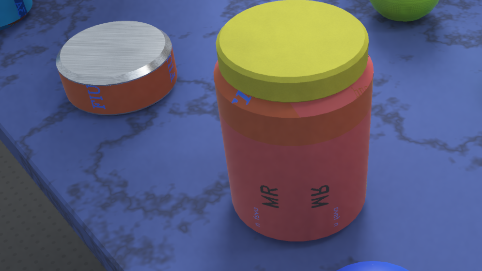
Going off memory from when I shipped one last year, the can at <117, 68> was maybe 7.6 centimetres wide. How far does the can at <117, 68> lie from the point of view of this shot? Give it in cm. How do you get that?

True size ≈ 8.2 cm
Edge pixels: (61, 79), (174, 57)
Apparent size = √((174 − 61)² + (79 − 57)²) = 115 px
Focal length ≈ 620 px
Depth = focal length × true size / apparent size = 620 × 8.2 / 115 = 44.2 cm
